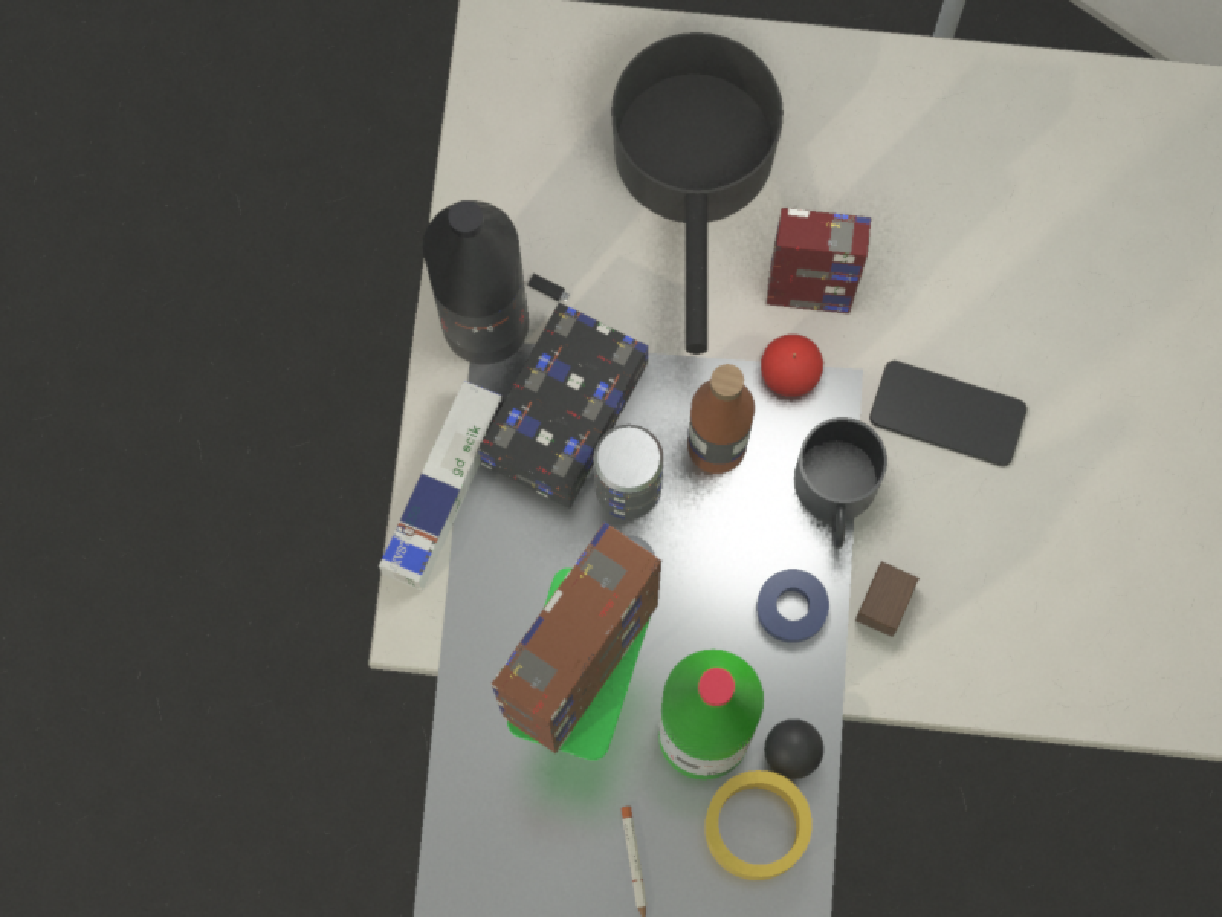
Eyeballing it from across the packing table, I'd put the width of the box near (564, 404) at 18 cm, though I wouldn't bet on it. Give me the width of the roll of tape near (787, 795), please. 10 cm
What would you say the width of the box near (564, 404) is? 10 cm
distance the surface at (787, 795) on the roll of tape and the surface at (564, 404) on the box 43 cm
